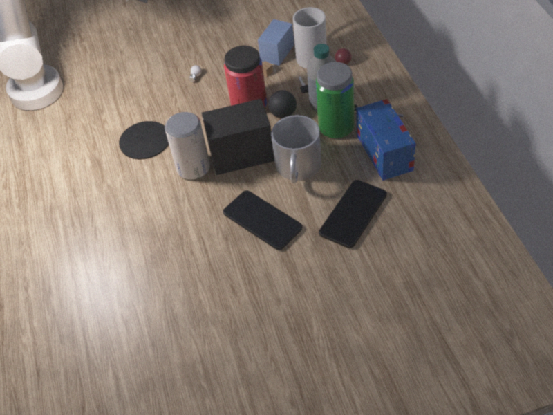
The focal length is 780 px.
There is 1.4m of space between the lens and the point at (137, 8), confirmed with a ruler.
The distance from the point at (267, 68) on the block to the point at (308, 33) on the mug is 0.1m.
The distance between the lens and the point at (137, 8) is 1.4m.
